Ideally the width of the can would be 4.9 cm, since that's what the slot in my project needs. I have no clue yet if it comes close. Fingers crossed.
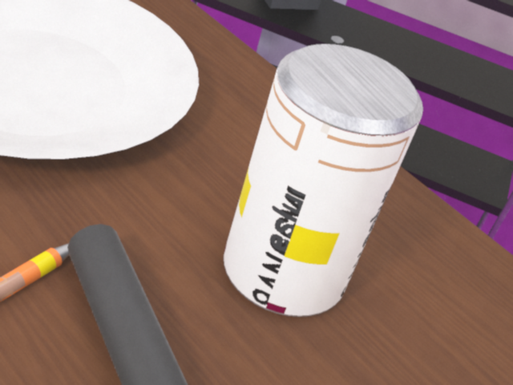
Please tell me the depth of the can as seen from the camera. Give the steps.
True size ≈ 6.4 cm
Edges: (252, 152), (380, 208)
Apparent size = sqrt((380 - 252)^2 + (208 - 152)^2) = 140 px
Focal length ≈ 810 px
Distance from the camera = focal length * true size / apparent size = 810 * 6.4 / 140 = 37.0 cm
